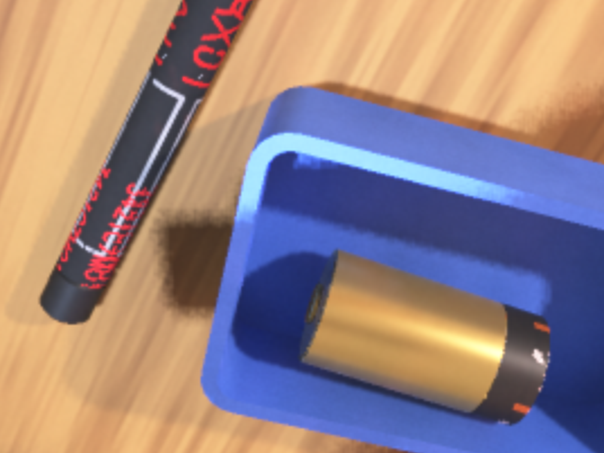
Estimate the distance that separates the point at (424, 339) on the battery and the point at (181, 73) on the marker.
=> 0.073m
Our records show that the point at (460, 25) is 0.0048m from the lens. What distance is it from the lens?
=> 0.0048m can't be right. It looks like about 0.174m.
